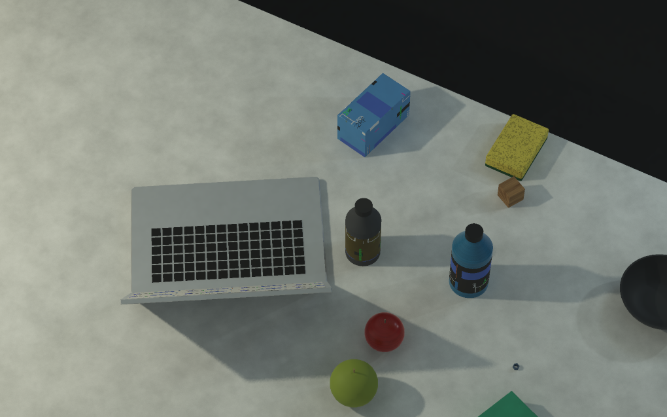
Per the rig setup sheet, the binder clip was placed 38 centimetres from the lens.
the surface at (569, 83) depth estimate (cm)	408
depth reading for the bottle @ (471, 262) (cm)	292
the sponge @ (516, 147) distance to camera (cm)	315
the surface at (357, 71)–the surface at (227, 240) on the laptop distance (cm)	45
